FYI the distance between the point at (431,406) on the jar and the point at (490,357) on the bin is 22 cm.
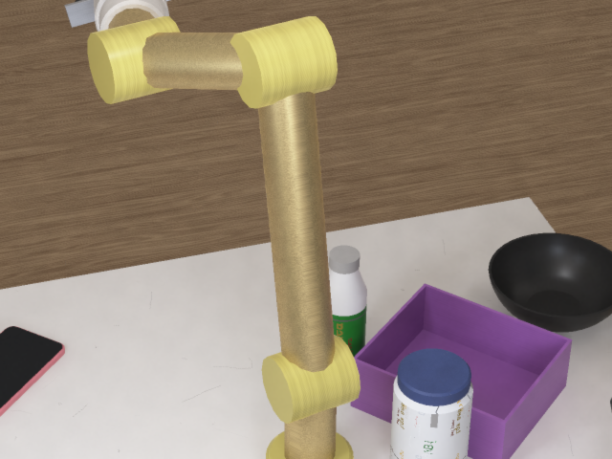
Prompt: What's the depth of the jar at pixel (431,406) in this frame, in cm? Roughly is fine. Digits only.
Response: 132

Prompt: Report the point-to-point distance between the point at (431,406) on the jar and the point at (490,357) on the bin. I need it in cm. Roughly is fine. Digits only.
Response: 22

